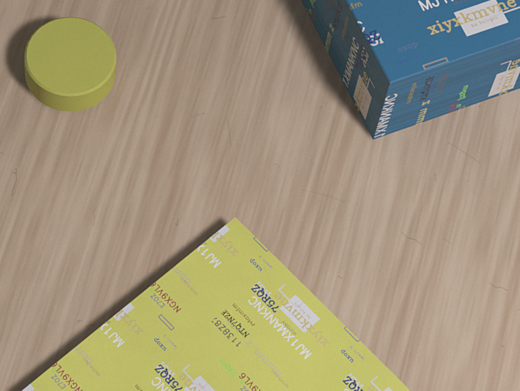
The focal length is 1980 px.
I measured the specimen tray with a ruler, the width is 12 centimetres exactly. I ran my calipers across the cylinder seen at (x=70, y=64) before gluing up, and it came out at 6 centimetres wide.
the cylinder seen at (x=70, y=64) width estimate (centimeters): 6
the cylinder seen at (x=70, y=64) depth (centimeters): 131
